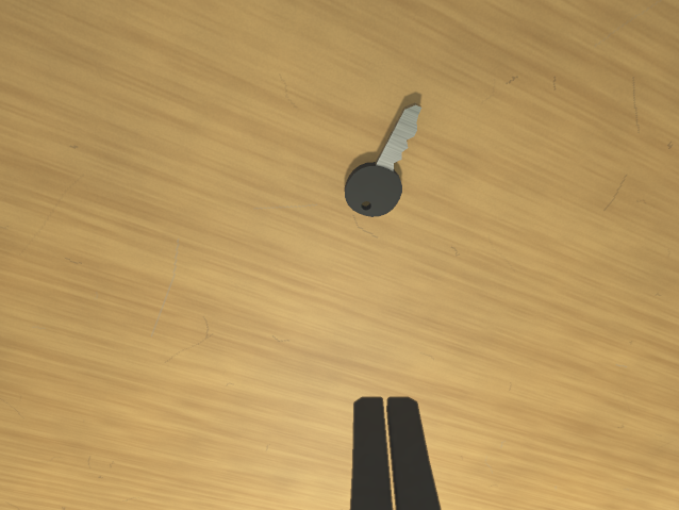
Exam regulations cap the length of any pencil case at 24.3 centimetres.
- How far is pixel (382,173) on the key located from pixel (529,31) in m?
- Roughly 0.069 m in a straight line.
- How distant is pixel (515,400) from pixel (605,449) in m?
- About 0.077 m.
